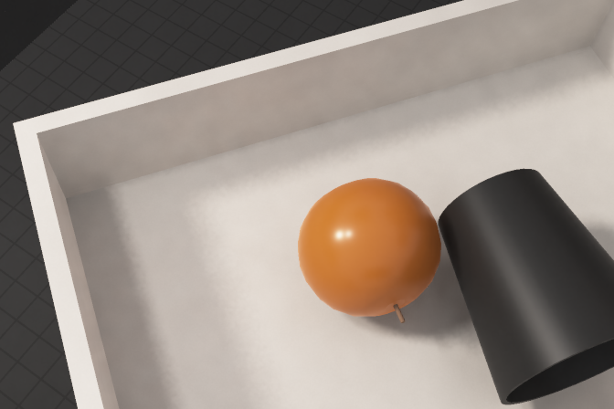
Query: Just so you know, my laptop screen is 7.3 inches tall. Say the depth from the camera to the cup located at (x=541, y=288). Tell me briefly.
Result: 14.9 inches, roughly.
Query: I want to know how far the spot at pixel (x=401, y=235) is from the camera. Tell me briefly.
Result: Roughly 15.6 inches.
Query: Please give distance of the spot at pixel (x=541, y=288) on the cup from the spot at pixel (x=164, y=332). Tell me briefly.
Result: That's roughly 8.1 inches.
